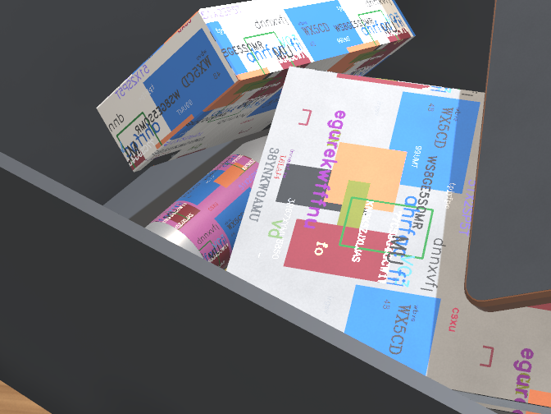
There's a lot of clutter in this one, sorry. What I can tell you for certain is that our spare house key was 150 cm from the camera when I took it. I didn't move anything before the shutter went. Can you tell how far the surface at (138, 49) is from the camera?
Roughly 59.2 cm.
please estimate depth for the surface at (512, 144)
Roughly 41.2 cm from the viewpoint.
